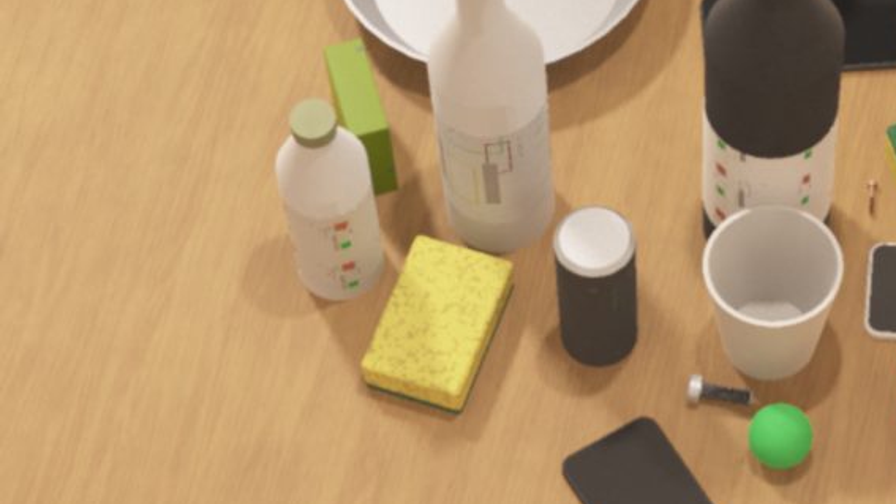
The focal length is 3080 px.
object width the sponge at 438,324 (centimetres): 7
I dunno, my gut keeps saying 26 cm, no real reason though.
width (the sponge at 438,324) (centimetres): 7
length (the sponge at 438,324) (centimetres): 11
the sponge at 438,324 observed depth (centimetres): 208
